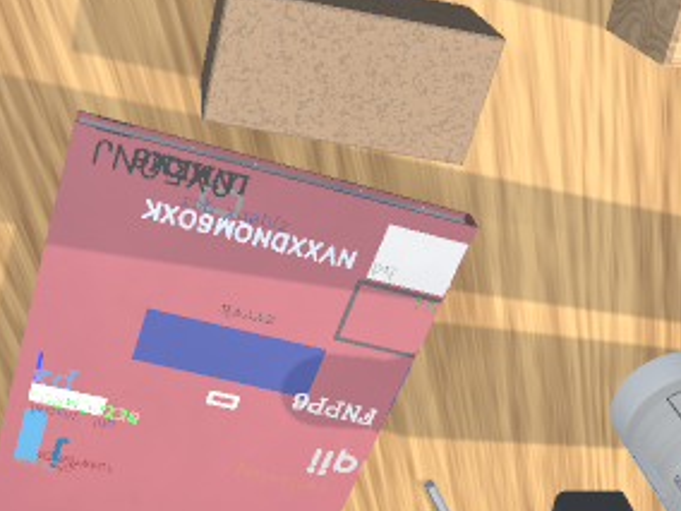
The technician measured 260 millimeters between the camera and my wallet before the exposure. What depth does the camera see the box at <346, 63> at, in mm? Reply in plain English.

The box at <346, 63> sits 251 millimeters from the camera.

